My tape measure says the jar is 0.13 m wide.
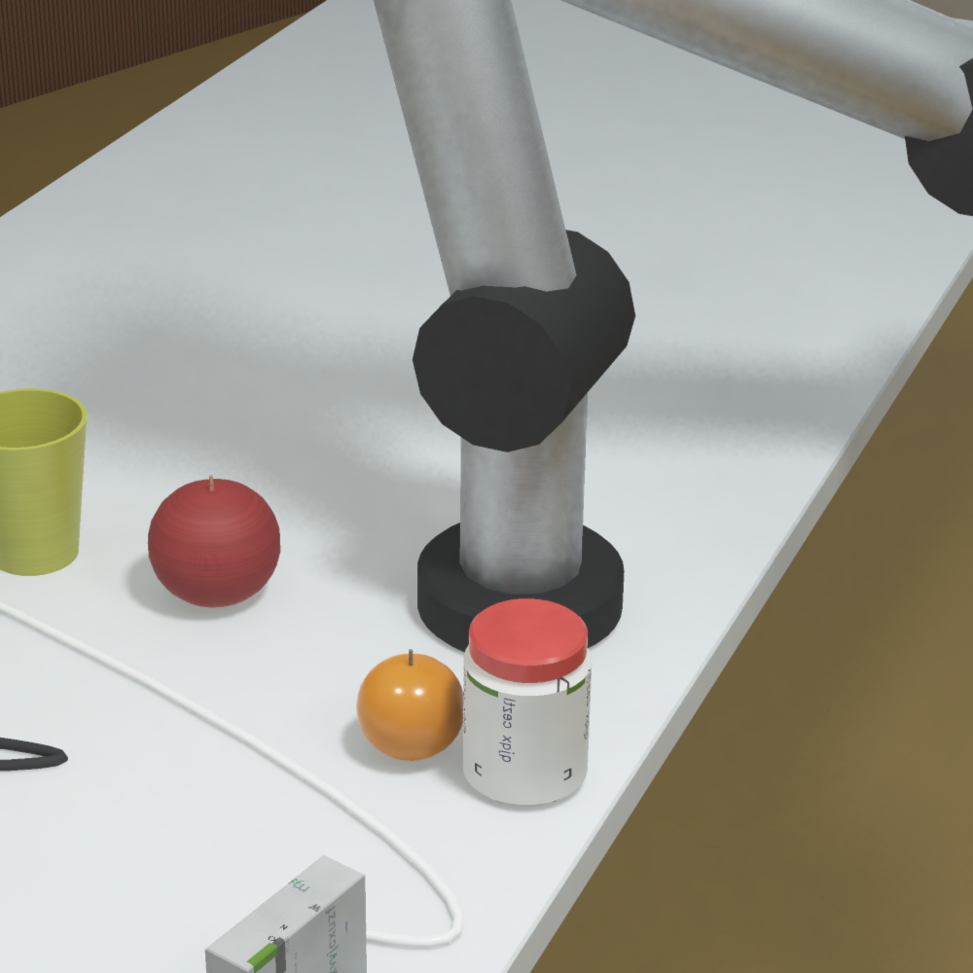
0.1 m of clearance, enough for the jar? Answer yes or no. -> no
